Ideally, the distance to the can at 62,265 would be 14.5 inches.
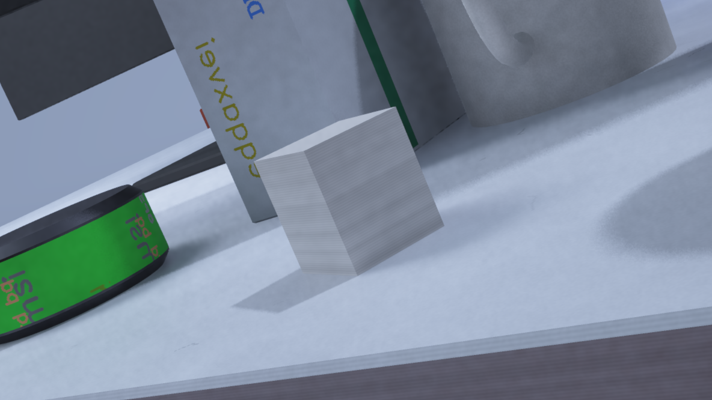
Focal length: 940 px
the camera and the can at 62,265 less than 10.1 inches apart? nope
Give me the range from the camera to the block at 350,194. Close to 9.5 inches.
